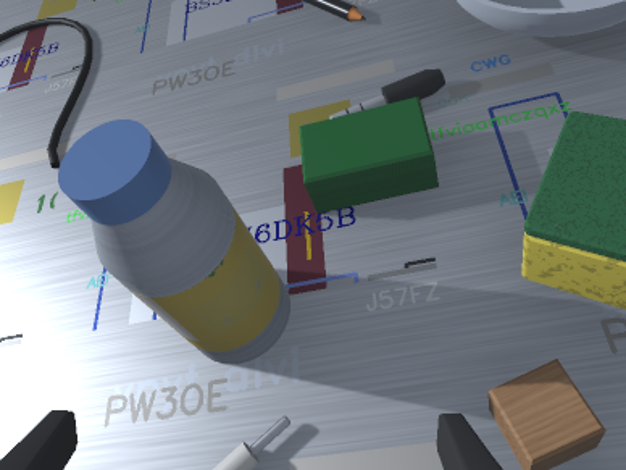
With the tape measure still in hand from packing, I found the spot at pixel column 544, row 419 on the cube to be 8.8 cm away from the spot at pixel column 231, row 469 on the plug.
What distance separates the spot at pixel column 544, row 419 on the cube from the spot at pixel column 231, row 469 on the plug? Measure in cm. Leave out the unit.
8.8
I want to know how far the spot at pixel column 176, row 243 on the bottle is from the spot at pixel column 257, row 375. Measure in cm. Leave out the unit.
6.8
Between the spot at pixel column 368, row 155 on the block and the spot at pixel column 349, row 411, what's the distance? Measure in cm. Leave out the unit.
8.5
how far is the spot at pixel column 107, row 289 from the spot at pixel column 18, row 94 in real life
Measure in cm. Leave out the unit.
16
